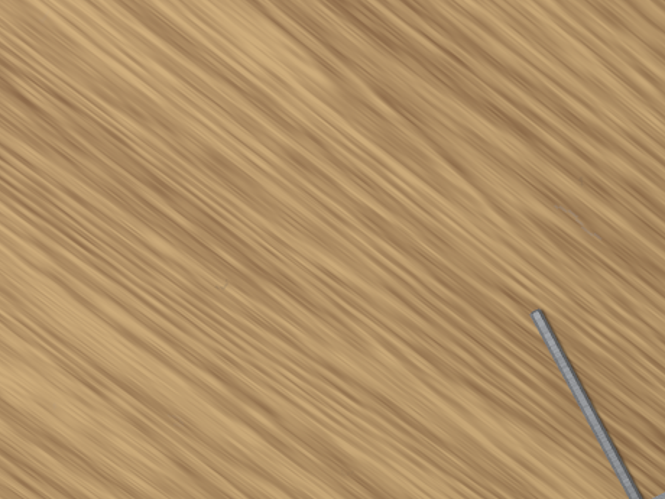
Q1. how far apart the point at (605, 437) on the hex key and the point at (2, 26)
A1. 200 millimeters

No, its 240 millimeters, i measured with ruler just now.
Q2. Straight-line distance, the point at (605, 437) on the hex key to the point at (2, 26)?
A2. 240 millimeters

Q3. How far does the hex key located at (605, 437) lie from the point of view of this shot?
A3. 253 millimeters

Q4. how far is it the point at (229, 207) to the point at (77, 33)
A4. 73 millimeters

